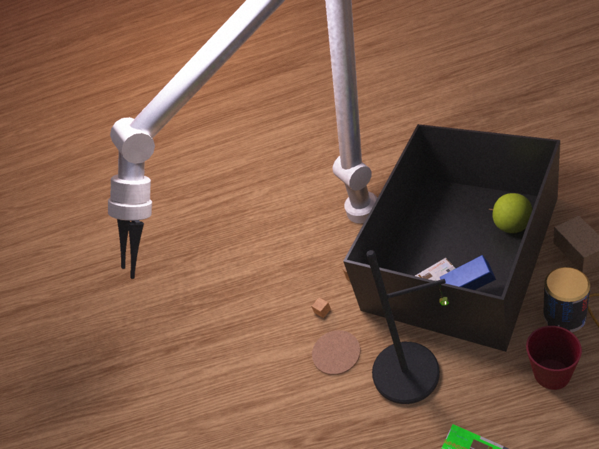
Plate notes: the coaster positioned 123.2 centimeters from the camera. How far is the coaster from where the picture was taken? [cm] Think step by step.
Depth = 123.2 cm (given)
There's nothing to calculate: the depth is 123.2 cm.
